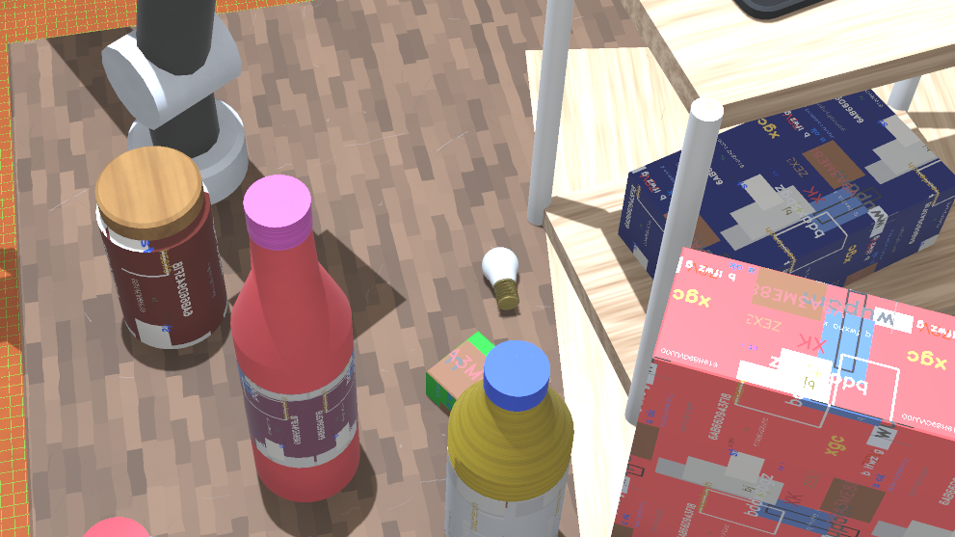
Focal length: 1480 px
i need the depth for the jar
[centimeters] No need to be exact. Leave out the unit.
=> 80
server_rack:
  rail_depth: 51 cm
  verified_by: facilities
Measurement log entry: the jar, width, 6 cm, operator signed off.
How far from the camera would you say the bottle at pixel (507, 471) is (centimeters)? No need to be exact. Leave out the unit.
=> 68
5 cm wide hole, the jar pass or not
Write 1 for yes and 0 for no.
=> 0
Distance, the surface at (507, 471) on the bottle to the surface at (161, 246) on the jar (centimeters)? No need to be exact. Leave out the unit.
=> 23
